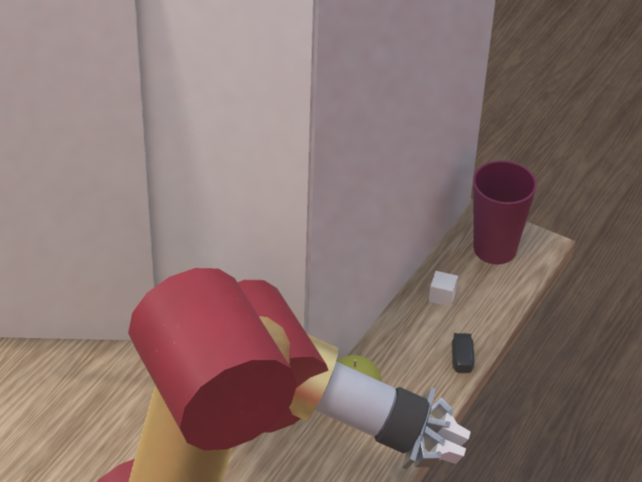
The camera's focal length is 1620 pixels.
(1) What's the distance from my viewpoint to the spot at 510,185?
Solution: about 198 cm
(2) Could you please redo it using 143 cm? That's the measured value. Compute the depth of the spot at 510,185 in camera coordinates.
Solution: 143 cm
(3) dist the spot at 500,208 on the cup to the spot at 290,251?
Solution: about 26 cm
